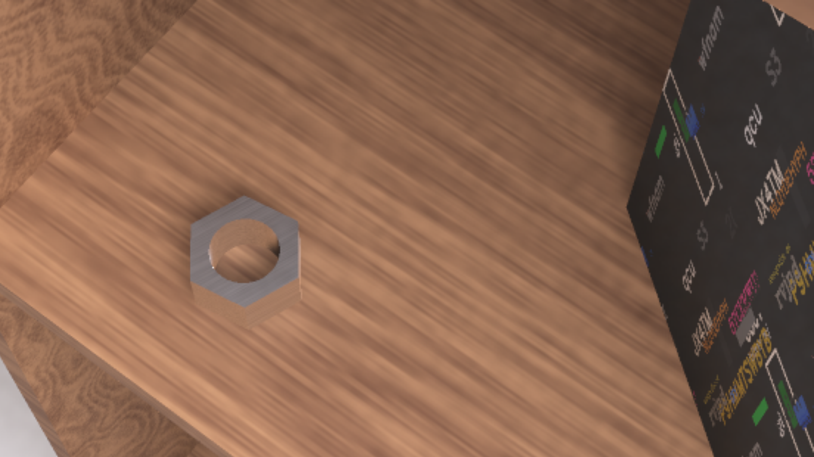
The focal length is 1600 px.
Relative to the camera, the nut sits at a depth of 388 millimetres.
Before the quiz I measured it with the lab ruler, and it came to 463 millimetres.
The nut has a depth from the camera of 463 millimetres.
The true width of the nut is 31 millimetres.
